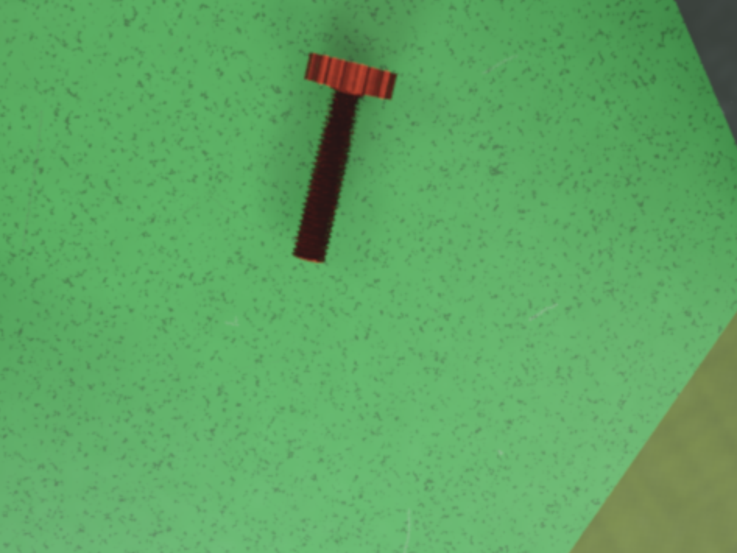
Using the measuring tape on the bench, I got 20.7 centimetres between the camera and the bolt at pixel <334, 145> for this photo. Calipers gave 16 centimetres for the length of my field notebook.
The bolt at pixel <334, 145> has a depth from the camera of 20.7 centimetres.
